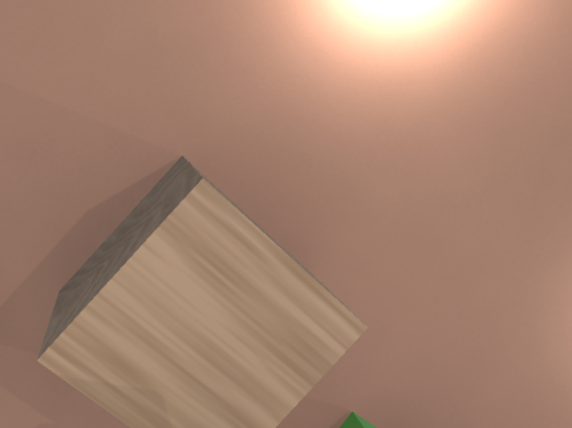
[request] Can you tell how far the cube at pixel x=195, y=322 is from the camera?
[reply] Around 120 millimetres
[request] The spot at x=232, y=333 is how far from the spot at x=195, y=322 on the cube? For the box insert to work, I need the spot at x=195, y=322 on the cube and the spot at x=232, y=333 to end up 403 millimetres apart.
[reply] Around 7 millimetres
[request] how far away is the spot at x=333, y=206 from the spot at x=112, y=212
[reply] Around 54 millimetres
